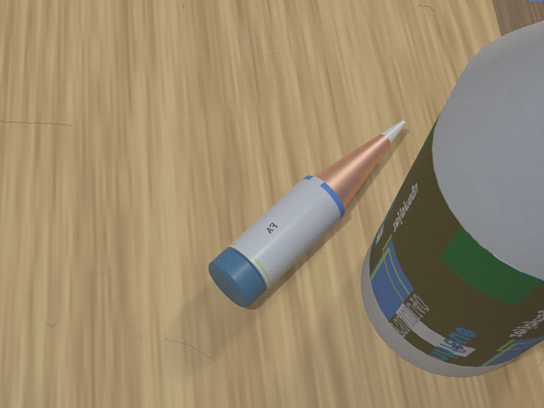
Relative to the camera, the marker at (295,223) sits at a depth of 231 millimetres.
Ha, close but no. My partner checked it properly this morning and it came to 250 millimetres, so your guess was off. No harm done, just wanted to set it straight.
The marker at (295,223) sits 250 millimetres from the camera.
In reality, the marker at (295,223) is 19 millimetres wide.
